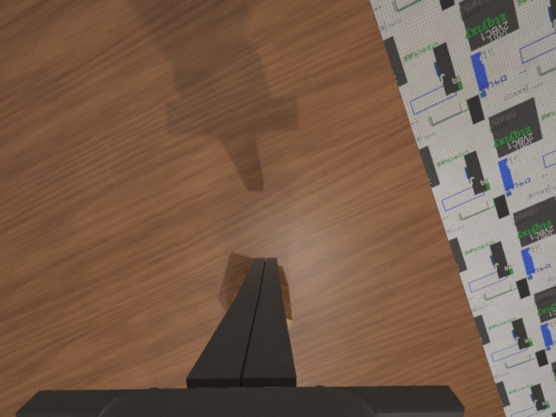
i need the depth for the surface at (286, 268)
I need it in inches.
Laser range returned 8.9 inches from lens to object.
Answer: 8.9 inches.
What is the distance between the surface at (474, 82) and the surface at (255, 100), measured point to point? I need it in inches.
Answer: Approximately 36.7 inches.
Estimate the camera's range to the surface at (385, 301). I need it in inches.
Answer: Approximately 9.3 inches.
